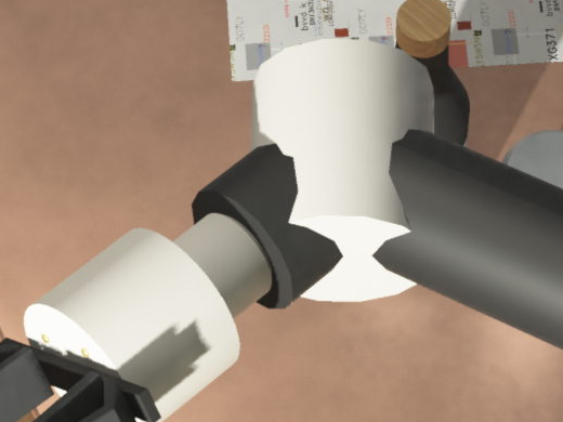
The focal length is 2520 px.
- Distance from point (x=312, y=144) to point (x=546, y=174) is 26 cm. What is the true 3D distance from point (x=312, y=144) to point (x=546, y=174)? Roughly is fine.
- 26 cm.
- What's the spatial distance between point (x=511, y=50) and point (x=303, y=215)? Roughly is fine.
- 45 cm.
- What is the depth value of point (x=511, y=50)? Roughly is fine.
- 155 cm.
